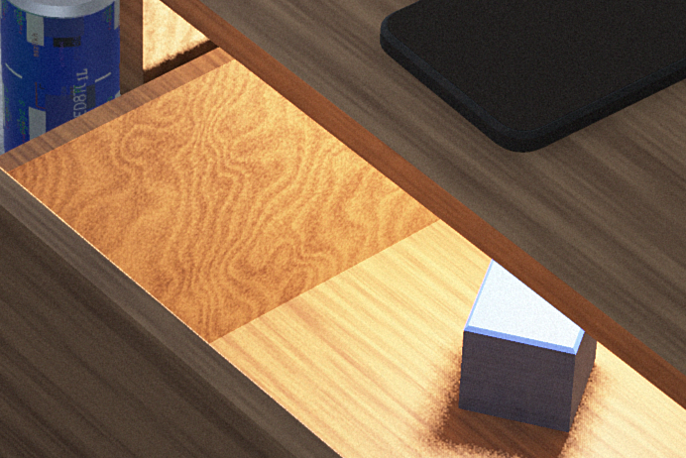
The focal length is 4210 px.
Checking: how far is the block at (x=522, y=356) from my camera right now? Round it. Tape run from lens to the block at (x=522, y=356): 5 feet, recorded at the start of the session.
5 feet
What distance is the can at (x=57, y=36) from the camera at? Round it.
approx. 8 feet
